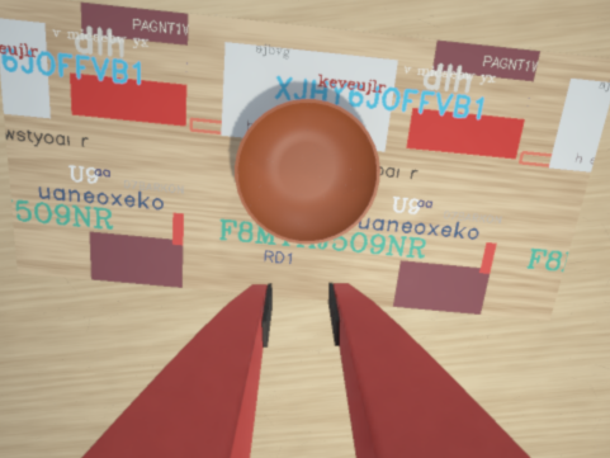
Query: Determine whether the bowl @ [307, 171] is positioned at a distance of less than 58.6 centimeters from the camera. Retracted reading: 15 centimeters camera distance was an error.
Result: yes
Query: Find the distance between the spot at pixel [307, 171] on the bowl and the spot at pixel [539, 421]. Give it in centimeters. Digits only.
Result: 39.7
